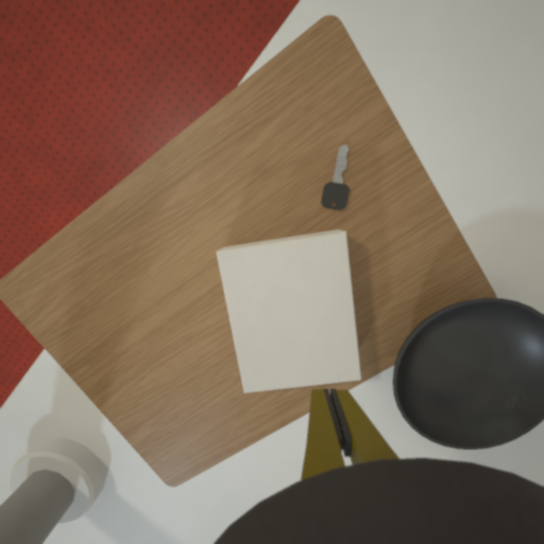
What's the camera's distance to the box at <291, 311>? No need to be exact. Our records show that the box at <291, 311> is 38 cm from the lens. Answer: 38 cm
